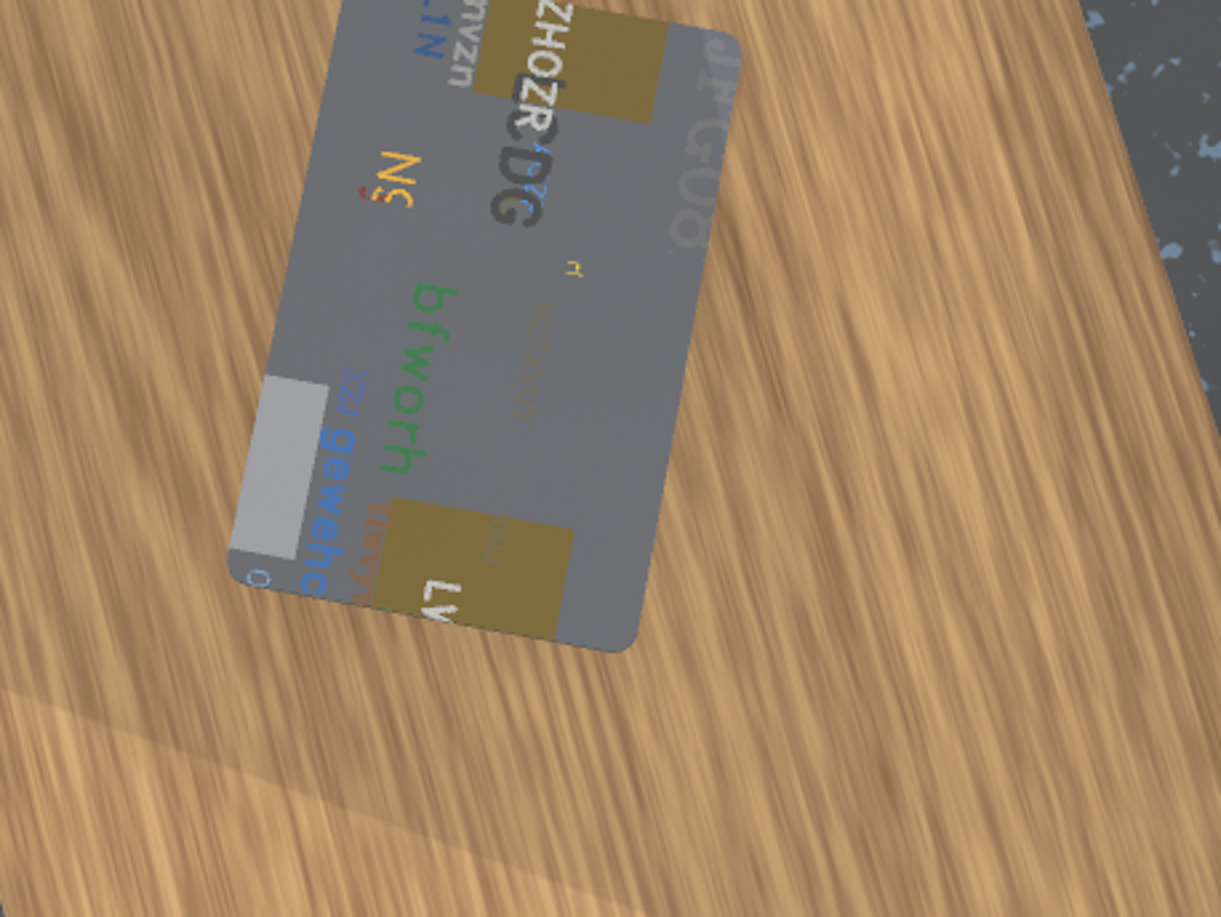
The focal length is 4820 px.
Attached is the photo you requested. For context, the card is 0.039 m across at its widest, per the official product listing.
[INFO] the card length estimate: 0.062 m
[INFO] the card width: 0.039 m
